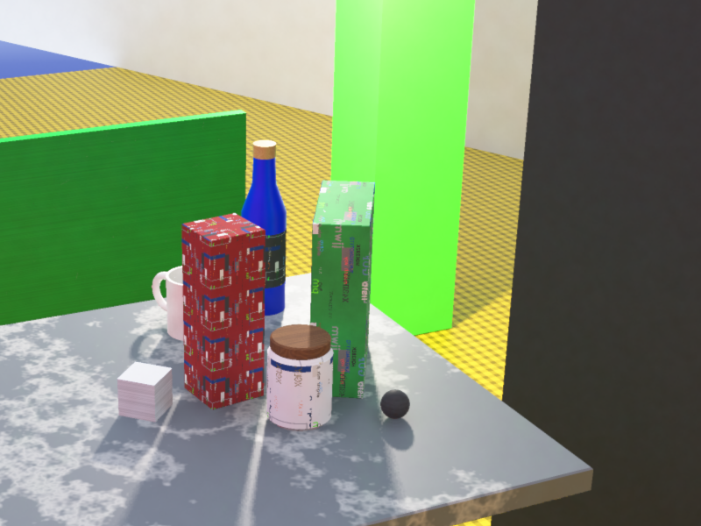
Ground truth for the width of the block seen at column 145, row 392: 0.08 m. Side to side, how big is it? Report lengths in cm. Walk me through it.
True size = 8.0 cm (as stated)
There's nothing to calculate: the width is 8.0 cm.
